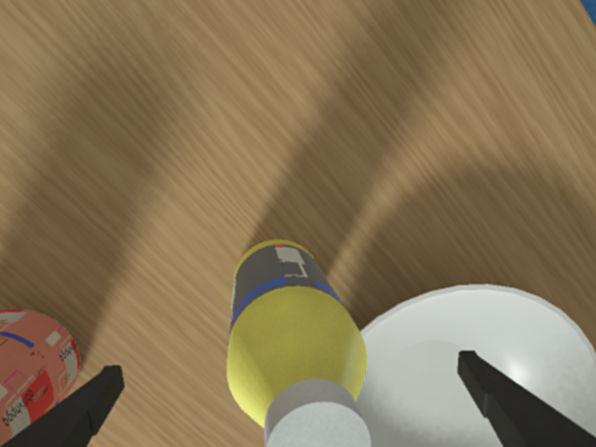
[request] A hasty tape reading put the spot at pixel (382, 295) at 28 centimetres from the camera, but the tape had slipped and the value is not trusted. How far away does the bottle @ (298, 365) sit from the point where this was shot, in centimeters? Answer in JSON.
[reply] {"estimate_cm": 14.5}
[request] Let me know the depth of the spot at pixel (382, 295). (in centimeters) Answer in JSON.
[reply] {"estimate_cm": 29.9}
